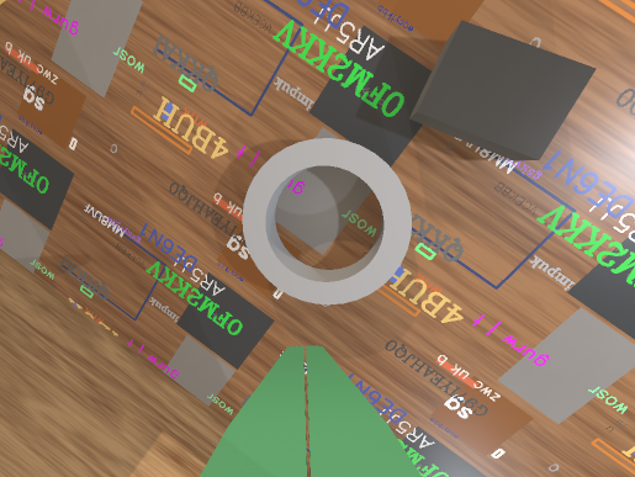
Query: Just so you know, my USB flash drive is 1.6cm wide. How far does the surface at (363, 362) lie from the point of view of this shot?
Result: roughly 24.4cm
